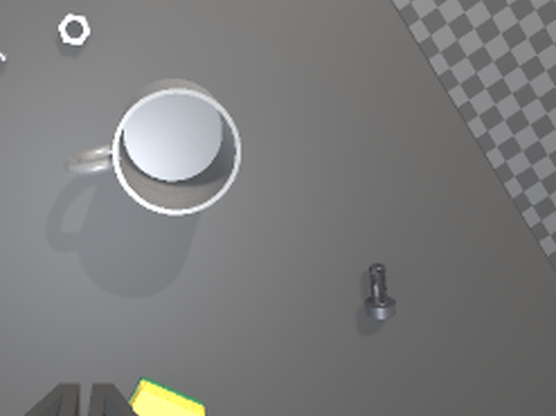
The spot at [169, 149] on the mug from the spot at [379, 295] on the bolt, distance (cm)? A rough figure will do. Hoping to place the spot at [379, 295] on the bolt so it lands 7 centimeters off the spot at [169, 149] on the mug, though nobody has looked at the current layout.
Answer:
~19 centimeters
